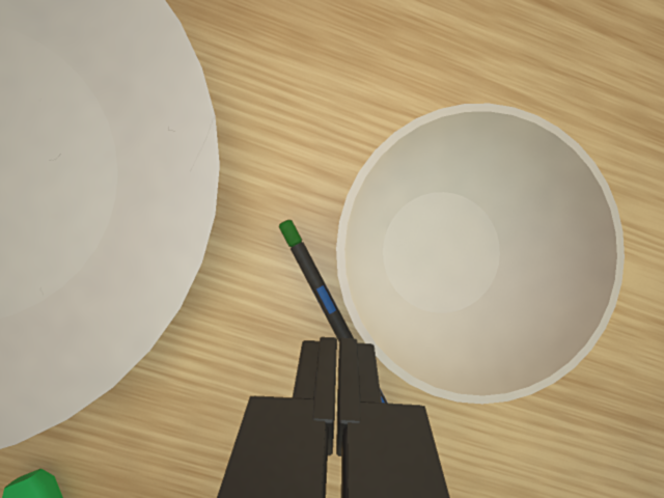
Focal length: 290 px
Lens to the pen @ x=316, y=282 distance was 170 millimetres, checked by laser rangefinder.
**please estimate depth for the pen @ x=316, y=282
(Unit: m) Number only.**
0.17

